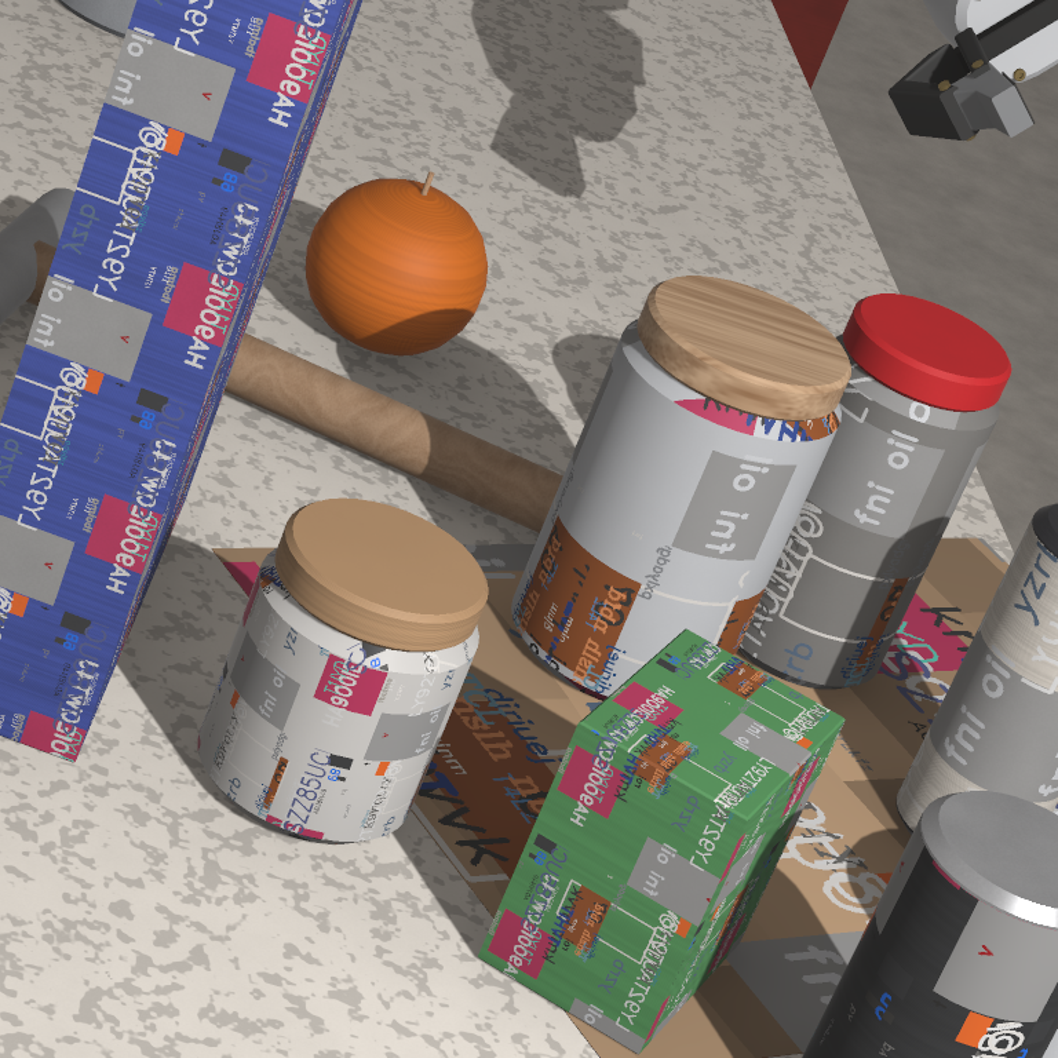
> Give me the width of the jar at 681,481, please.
3.3 in
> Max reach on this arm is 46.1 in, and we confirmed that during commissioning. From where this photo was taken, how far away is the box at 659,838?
45.8 in
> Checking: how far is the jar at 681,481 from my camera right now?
52 in
